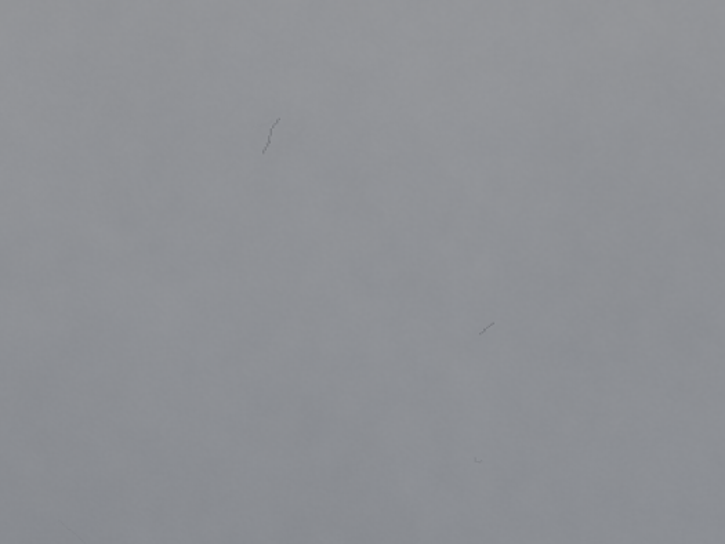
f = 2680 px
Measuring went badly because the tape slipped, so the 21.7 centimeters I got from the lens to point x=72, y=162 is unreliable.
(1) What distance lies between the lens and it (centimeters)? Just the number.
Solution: 34.5
